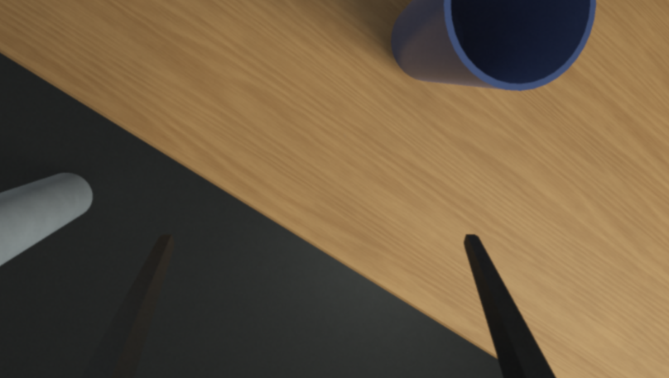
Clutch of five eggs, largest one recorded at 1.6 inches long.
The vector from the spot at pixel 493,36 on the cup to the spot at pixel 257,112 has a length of 5.8 inches.
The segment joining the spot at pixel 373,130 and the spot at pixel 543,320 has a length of 7.9 inches.
